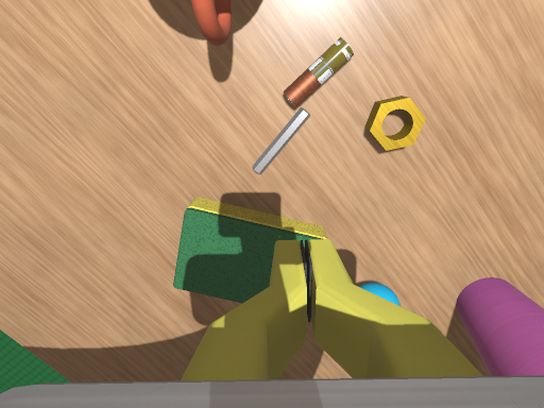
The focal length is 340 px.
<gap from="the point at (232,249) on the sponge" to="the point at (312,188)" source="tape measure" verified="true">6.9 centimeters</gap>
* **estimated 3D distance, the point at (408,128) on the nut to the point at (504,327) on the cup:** 13.7 centimeters
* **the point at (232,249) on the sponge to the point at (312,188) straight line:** 6.9 centimeters
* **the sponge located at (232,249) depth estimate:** 22.4 centimeters
